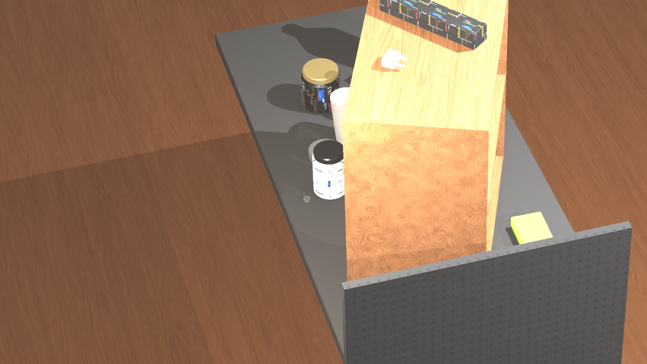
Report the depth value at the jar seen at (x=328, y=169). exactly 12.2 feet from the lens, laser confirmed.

12.2 feet

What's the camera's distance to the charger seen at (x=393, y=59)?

11.3 feet

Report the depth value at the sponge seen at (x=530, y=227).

12 feet

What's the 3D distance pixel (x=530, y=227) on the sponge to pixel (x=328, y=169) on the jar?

1.1 feet

